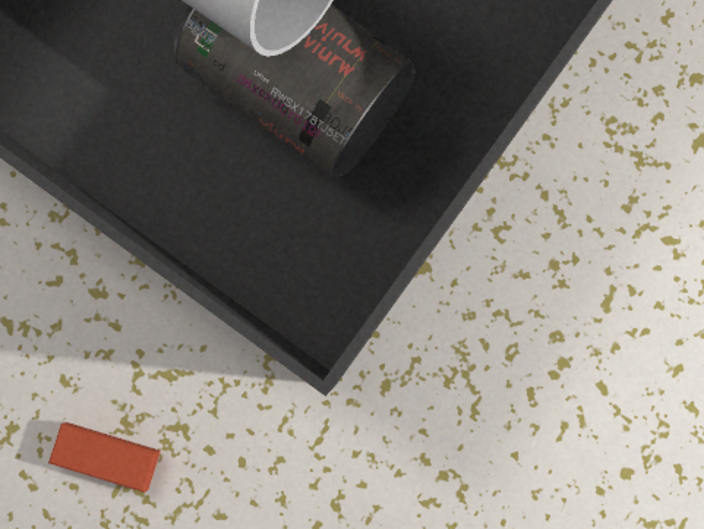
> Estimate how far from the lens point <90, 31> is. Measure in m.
0.597
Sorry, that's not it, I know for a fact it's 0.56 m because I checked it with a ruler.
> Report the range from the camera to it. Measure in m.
0.56
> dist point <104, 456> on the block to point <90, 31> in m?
0.224
